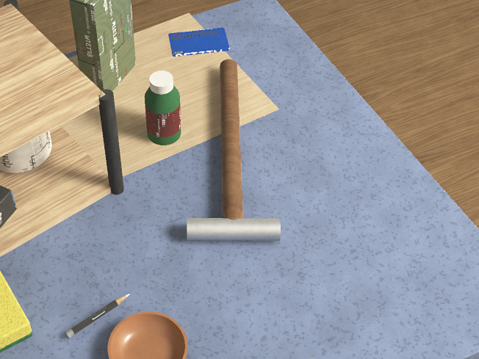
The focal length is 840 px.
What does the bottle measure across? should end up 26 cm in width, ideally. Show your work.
Distance from the camera ≈ 107.0 cm
Opposite edges: (145, 108), (179, 107)
Span in pixels = sqrt((179 - 145)^2 + (108 - 107)^2) = 34 px
Real span = distance from the camera * span in pixels / focal length = 107.0 * 34 / 840 = 4.3 cm
